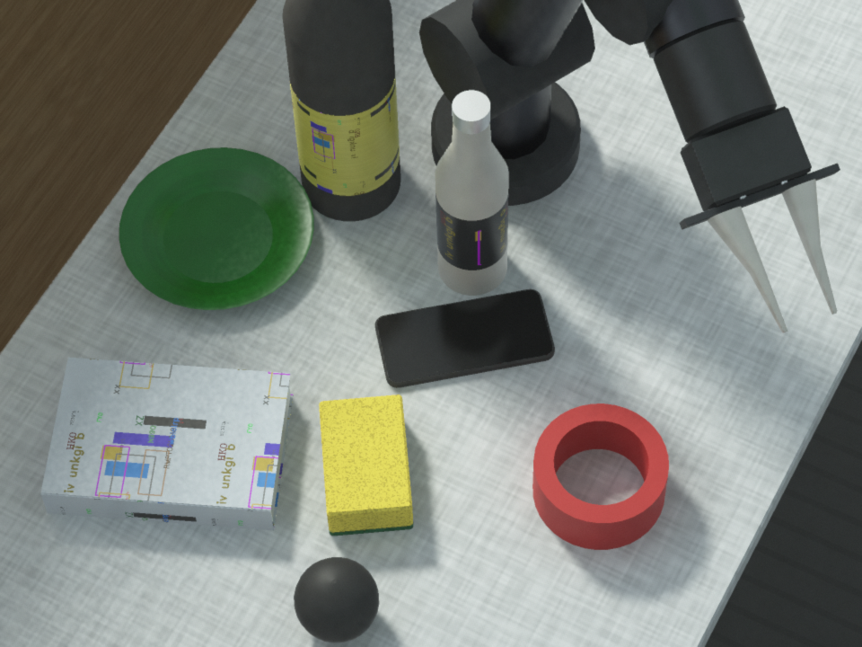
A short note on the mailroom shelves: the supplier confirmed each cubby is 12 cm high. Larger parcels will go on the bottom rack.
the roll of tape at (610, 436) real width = 11 cm
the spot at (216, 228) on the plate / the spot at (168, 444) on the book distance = 23 cm
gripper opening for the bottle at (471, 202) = 6 cm
